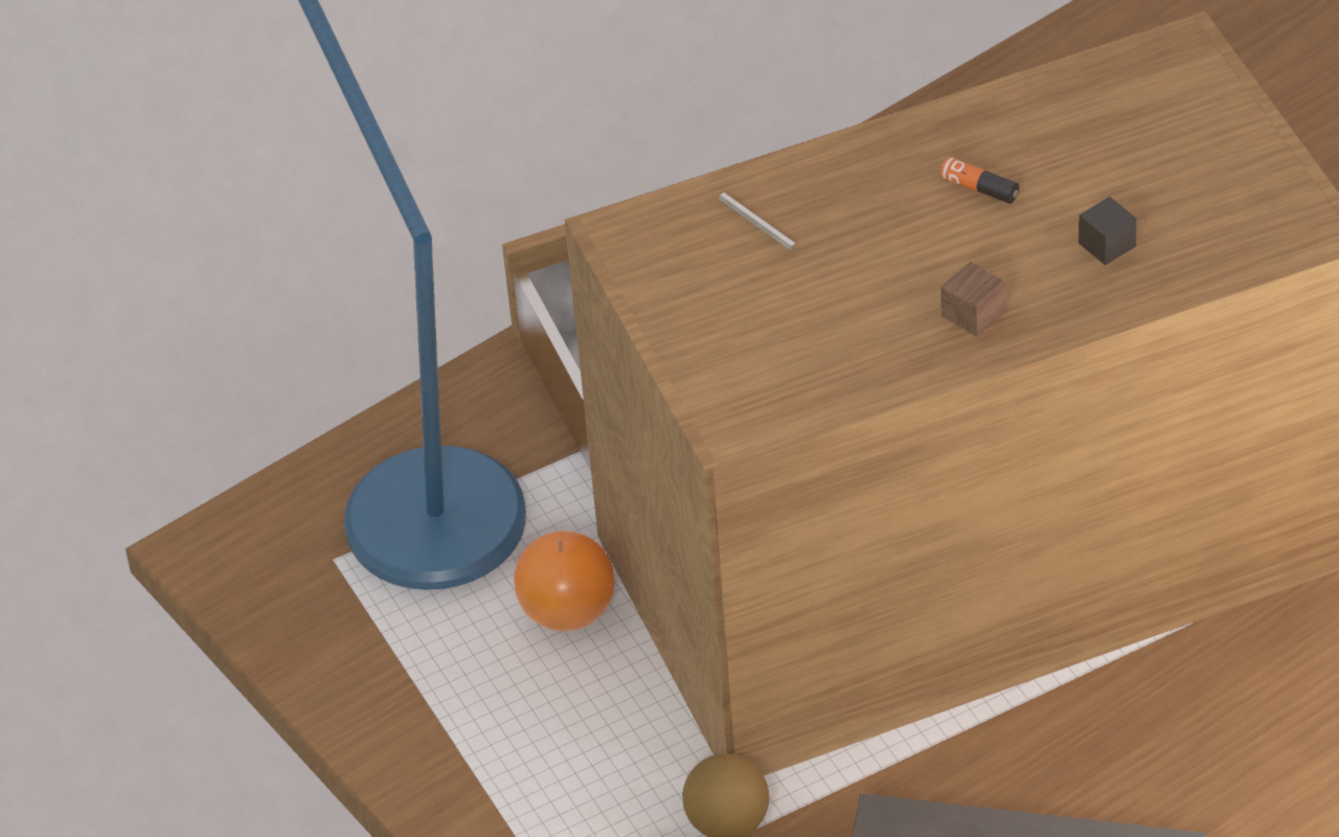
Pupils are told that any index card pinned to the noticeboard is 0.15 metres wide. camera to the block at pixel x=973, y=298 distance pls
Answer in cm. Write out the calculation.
True size ≈ 4.1 cm
Opposite edges: (945, 282), (1000, 315)
Size in pixels = √((1000 - 945)² + (315 - 282)²) = 64 px
Focal length ≈ 4520 px
Depth = focal length · true size / size in pixels = 4520 · 4.1 / 64 = 289.6 cm
